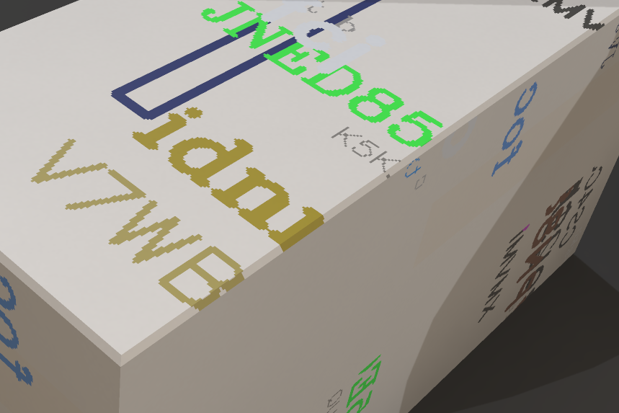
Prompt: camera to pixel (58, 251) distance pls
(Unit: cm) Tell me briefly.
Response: The camera is 13 cm from pixel (58, 251).

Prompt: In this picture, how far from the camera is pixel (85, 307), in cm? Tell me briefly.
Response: Roughly 12.4 cm.

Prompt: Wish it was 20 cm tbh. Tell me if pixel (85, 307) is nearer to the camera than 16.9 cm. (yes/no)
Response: Yes.

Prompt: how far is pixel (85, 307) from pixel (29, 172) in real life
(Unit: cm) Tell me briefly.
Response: It comes to 2.6 cm.

